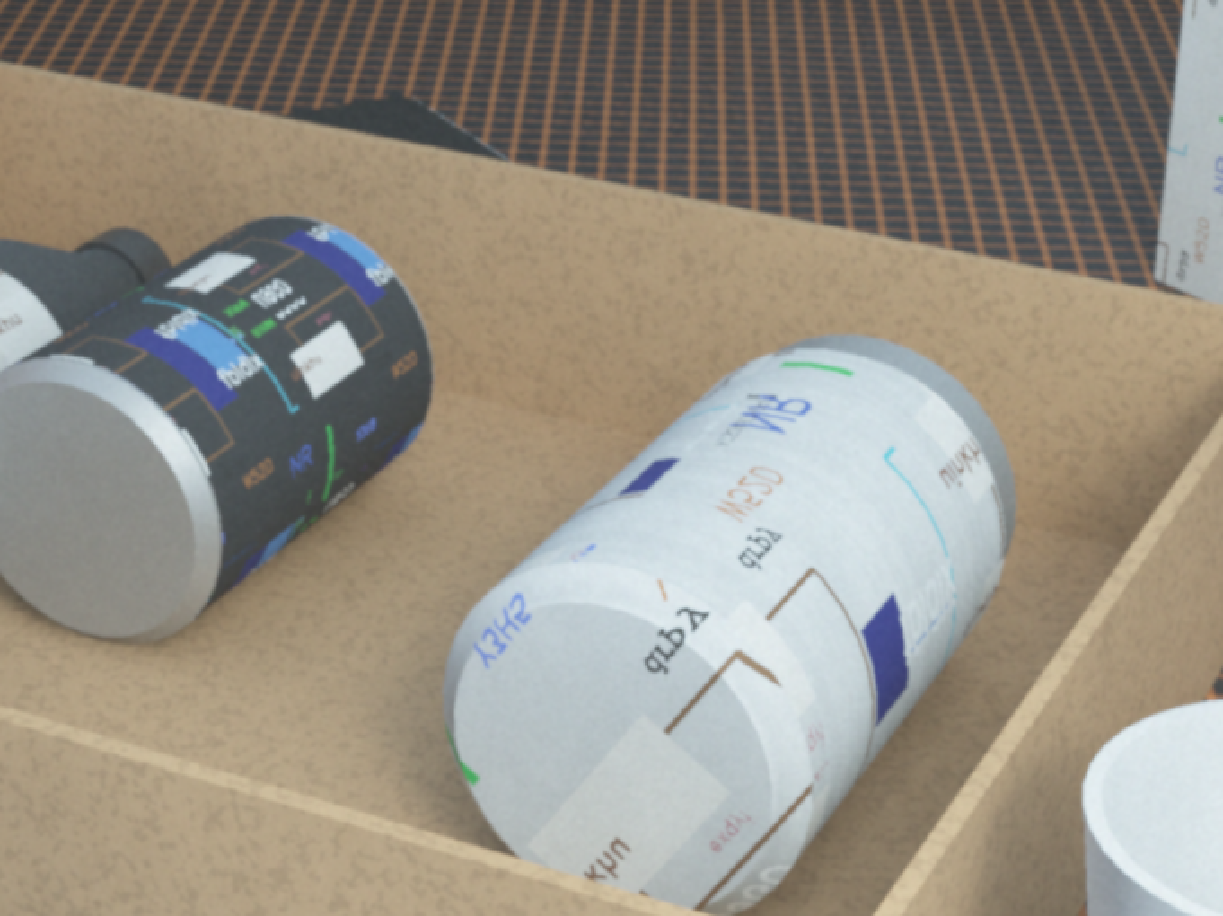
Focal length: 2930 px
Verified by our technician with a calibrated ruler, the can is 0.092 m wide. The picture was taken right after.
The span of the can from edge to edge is 0.092 m.
